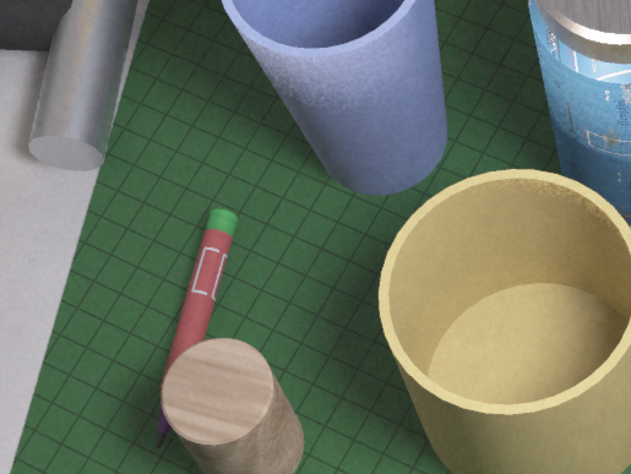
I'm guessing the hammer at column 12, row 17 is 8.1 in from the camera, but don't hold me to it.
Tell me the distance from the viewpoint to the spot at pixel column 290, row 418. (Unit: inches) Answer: 27.9
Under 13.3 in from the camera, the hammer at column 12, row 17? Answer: No
